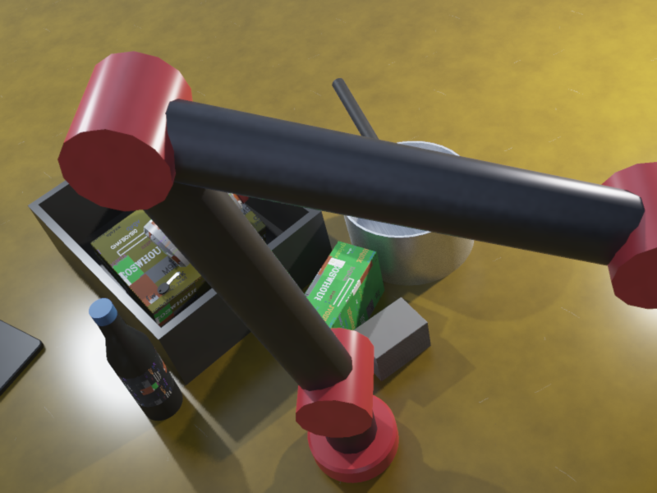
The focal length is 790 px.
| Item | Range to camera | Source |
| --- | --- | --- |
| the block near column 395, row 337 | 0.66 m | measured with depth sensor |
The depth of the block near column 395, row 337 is 0.66 m.
